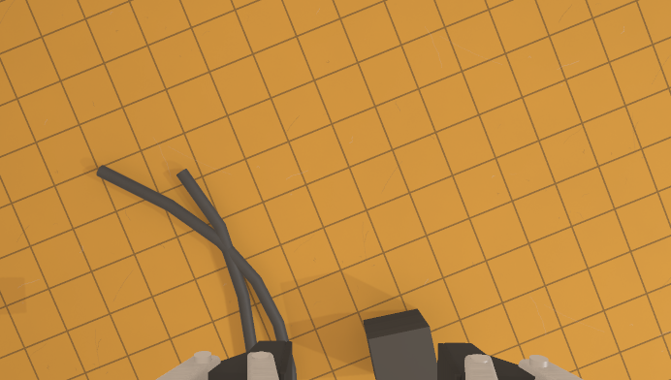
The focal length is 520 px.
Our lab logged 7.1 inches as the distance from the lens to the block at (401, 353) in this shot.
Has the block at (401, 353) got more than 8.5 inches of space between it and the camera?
no
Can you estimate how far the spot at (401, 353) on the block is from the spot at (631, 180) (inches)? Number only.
4.4
